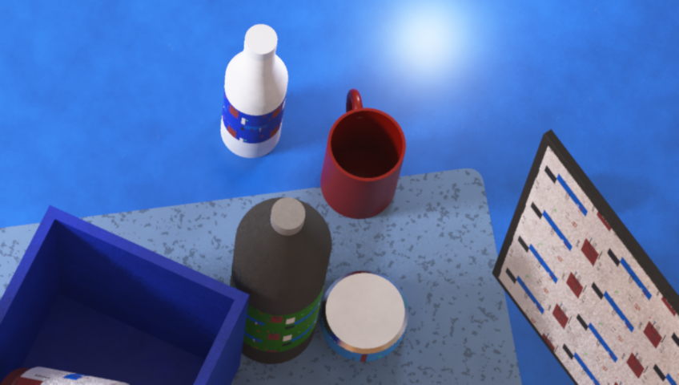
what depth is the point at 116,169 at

2.93 meters

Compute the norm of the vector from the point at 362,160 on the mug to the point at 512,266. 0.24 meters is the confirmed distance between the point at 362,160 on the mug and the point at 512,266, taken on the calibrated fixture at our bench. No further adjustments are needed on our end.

0.24 meters

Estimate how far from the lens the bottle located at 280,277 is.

2.43 meters

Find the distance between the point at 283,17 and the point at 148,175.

0.2 meters

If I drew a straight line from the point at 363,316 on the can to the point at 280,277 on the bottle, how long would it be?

0.21 meters

